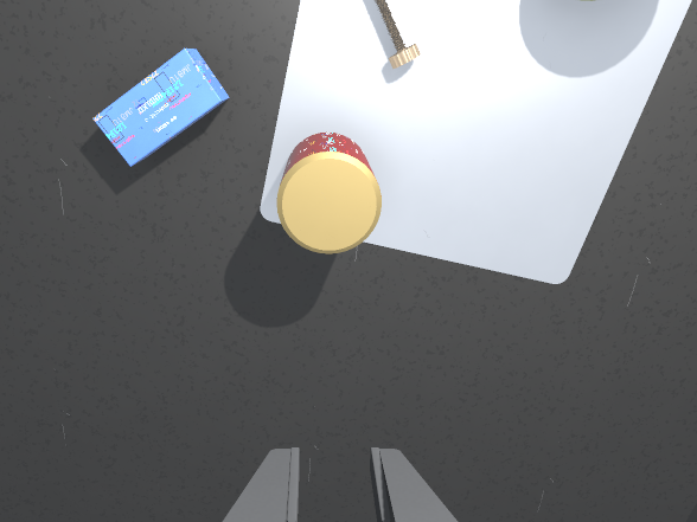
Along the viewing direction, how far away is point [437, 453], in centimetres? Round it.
59
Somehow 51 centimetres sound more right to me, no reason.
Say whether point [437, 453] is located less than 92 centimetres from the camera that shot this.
yes
